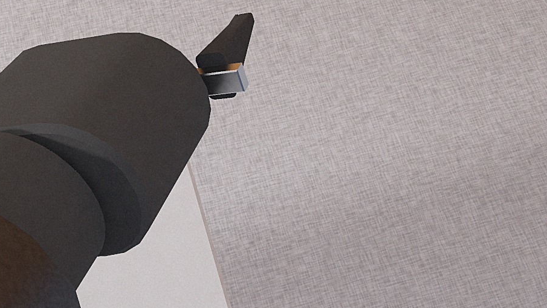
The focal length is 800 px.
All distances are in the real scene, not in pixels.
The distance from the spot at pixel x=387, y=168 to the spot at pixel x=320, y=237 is 0.152 m.
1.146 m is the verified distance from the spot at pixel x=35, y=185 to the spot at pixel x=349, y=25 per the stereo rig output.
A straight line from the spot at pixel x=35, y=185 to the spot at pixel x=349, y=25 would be 1.146 m long.
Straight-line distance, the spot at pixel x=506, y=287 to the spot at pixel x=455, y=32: 0.424 m.
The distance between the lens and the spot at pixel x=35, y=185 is 0.216 m.
